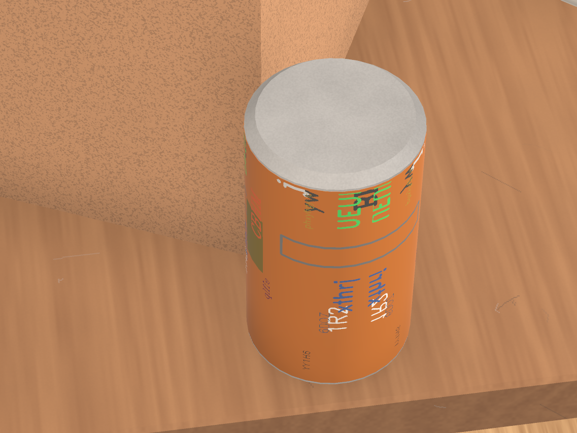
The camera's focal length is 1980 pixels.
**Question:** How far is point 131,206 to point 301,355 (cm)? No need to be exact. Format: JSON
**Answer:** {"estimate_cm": 11}

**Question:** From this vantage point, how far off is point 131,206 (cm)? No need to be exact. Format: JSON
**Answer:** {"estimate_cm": 83}

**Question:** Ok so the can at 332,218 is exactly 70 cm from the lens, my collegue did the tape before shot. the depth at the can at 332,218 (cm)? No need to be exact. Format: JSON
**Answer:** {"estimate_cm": 70}

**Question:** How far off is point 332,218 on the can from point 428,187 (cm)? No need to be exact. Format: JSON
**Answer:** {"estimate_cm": 16}

